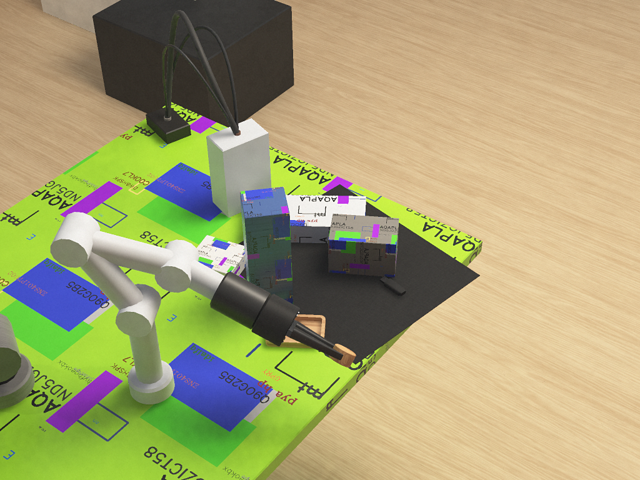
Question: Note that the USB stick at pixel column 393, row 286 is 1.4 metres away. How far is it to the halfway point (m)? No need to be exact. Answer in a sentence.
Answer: That comes to 0.7 metres.

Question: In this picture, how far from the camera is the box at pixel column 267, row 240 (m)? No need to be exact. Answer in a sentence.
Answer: It's 1.3 metres away.

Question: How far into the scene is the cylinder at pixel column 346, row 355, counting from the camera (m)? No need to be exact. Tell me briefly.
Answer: Depth: 1.2 metres.

